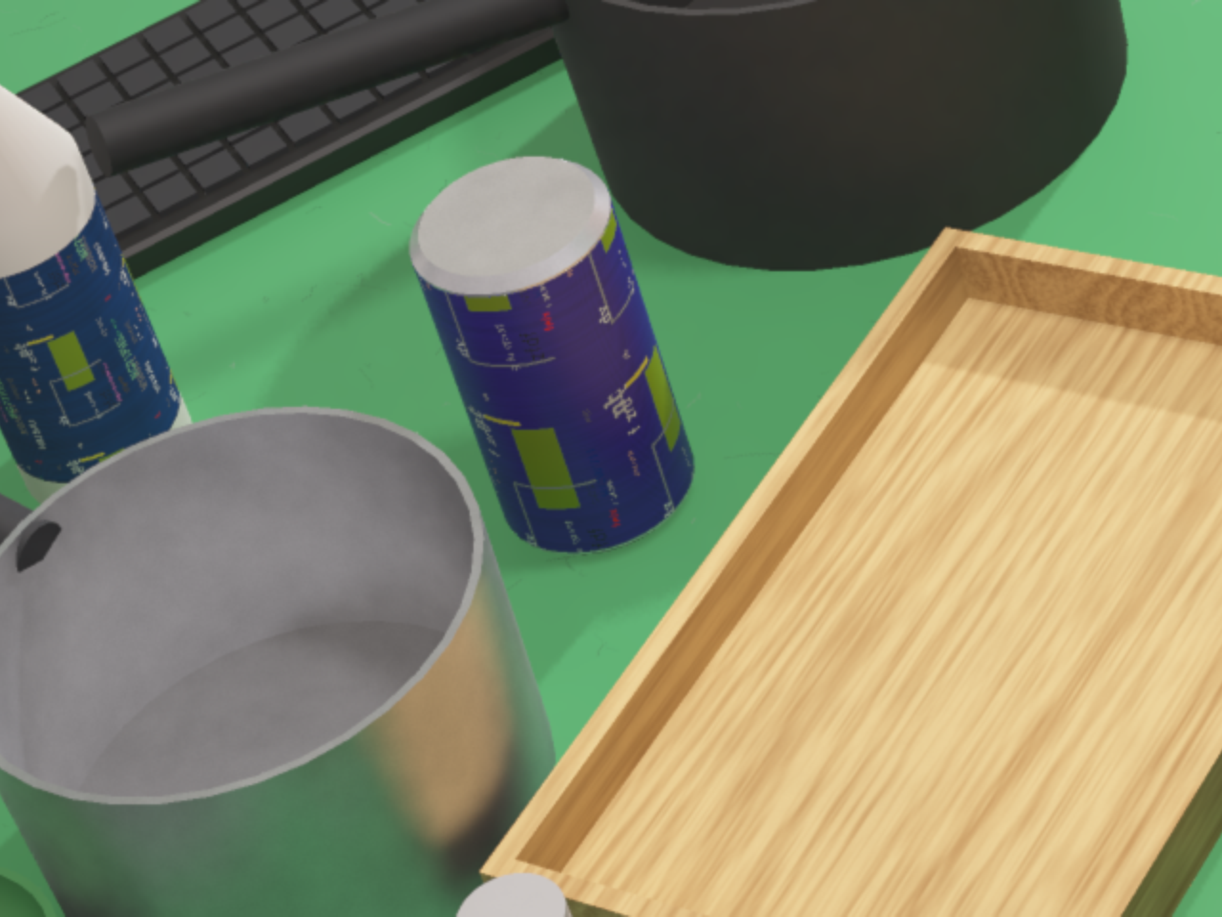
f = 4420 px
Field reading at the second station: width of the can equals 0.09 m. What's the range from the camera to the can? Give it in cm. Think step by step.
Actual span ≈ 9.0 cm (from the question)
Edges: (459, 387), (649, 324)
Span in pixels = √((649 − 459)² + (387 − 324)²) = 200 px
Distance from the camera = focal length × actual span / span in pixels = 4420 × 9.0 / 200 = 198.9 cm
